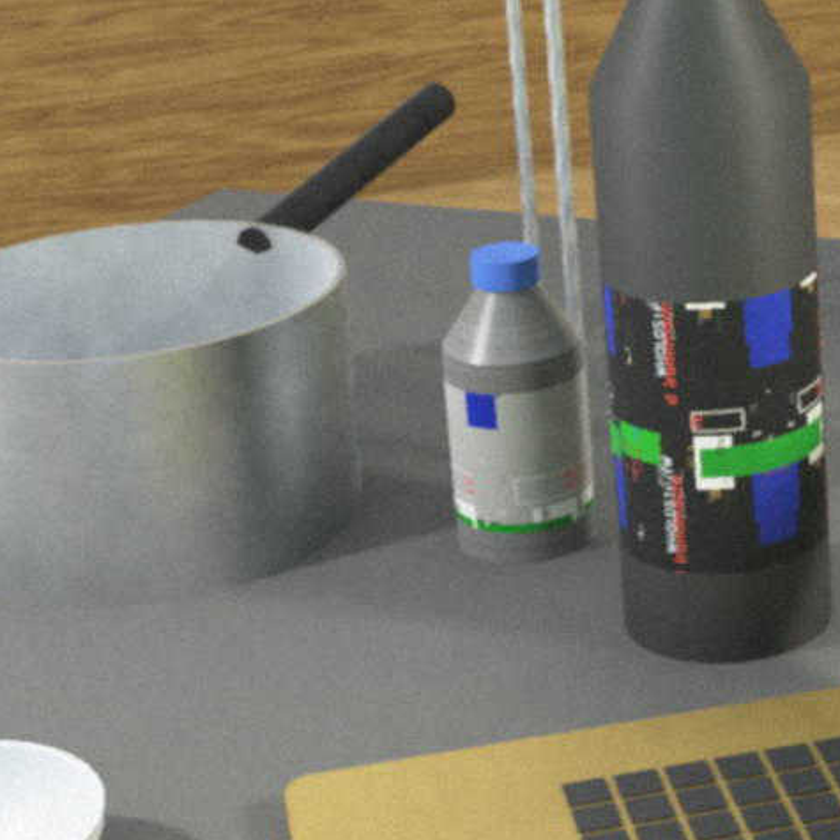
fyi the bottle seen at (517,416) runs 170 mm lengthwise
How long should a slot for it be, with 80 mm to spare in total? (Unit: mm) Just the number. 250
